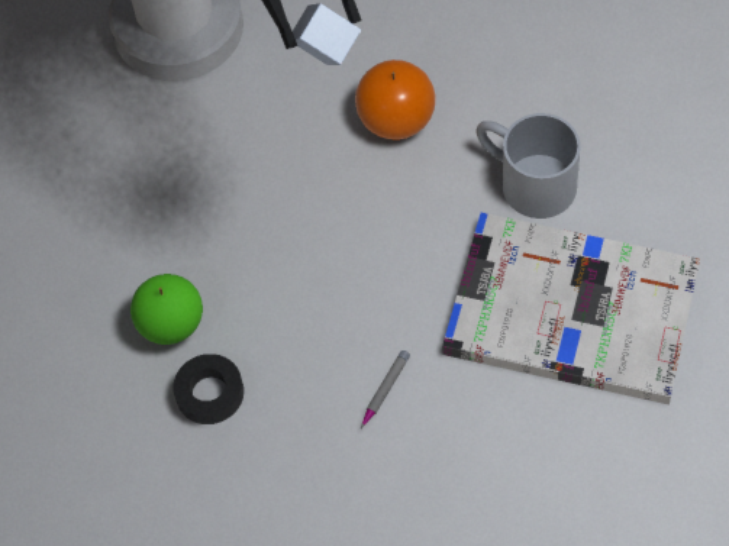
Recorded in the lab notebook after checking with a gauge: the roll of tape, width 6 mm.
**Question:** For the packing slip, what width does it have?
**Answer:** That 6 mm doesn't fit this picture. I'd estimate 6cm.

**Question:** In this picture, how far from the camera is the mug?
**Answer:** 184cm.

